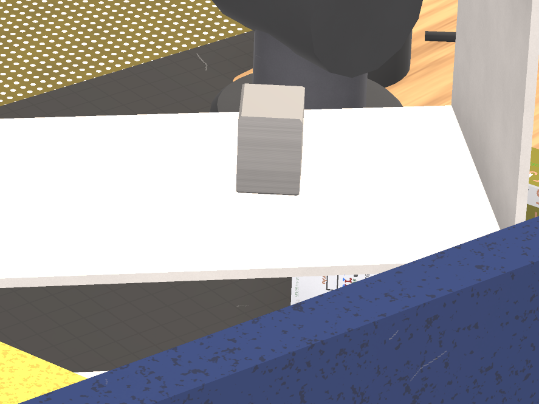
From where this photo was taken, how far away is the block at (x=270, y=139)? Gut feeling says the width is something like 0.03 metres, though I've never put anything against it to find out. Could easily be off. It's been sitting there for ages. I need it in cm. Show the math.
Real size: about 3.2 cm
Edges: (238, 137), (302, 141)
Size in pixels = sqrt((302 - 238)^2 + (141 - 137)^2) = 64 px
Focal length: about 3430 px
Depth = focal length * real size / size in pixels = 3430 * 3.2 / 64 = 171.5 cm
